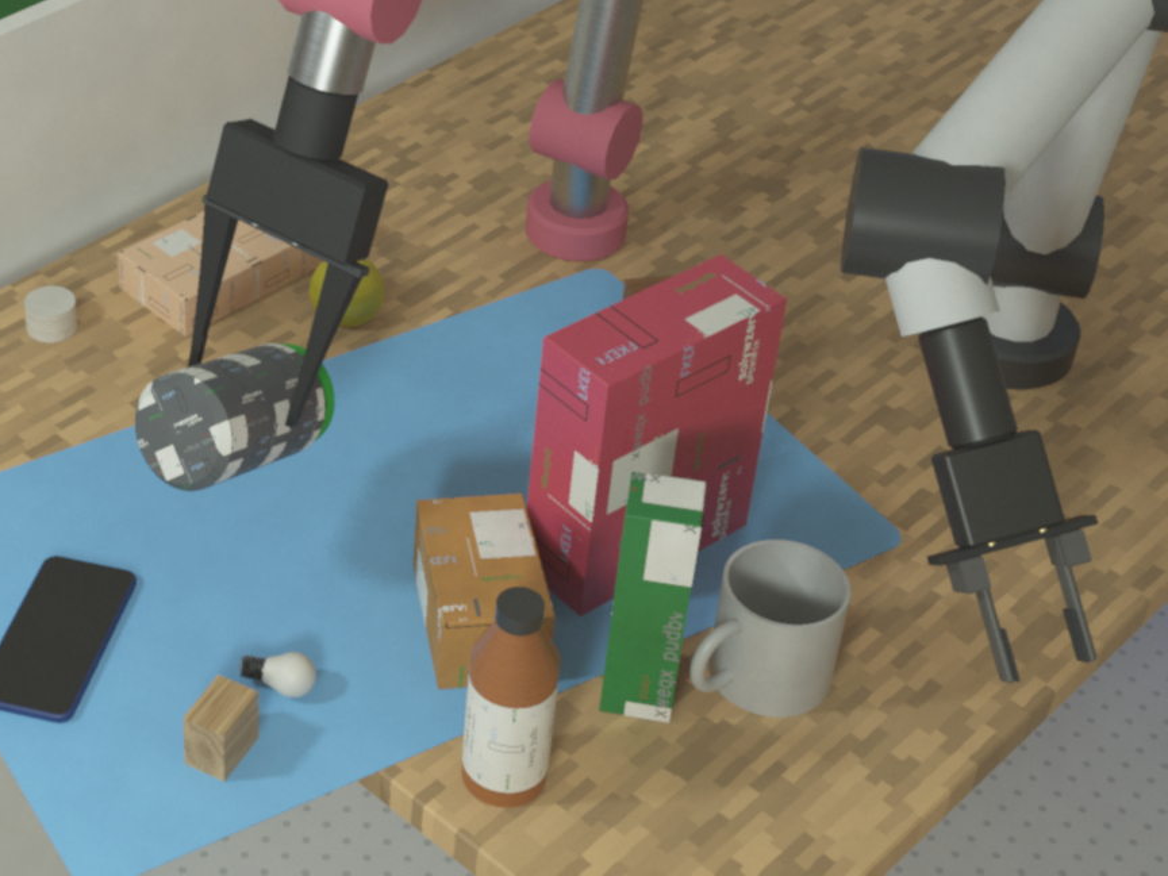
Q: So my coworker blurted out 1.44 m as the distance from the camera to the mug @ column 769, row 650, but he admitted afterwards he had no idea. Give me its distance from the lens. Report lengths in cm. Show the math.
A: Real size ≈ 8.3 cm
Edges: (718, 607), (838, 649)
Apparent size = √((838 - 718)² + (649 - 607)²) = 127 px
Focal length ≈ 2190 px
Depth = focal length · real size / apparent size = 2190 · 8.3 / 127 = 143.1 cm
